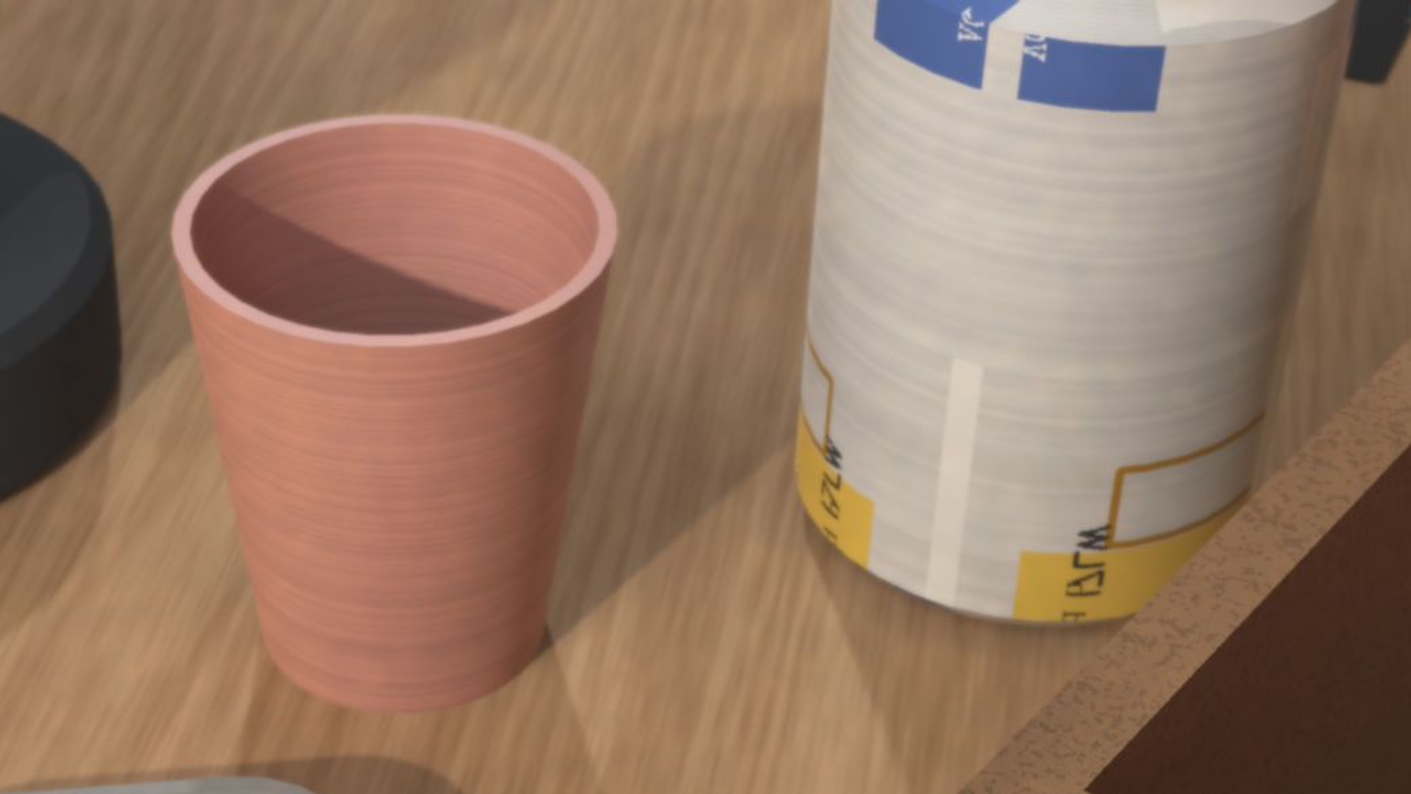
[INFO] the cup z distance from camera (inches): 18.2
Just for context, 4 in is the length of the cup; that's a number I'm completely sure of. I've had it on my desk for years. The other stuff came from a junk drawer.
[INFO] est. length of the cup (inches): 4
